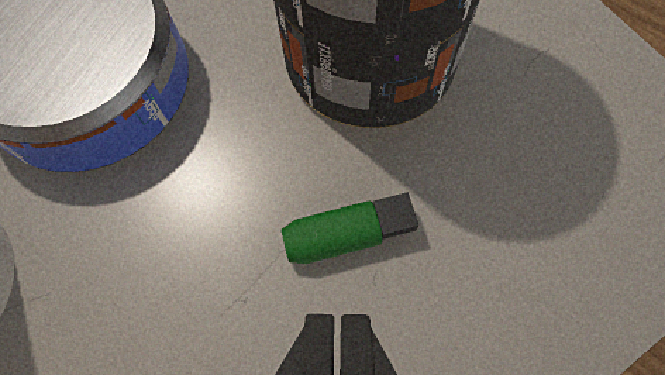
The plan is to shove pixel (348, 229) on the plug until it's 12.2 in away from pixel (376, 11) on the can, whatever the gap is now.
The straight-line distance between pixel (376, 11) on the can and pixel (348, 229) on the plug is 3 in.
